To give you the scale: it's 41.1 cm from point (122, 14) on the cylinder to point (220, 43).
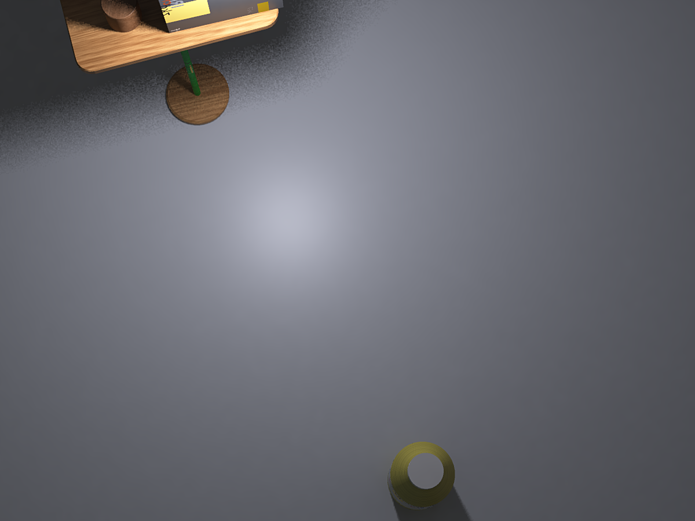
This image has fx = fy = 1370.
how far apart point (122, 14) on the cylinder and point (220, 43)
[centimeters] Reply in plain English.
A straight line from point (122, 14) on the cylinder to point (220, 43) would be 41.1 cm long.
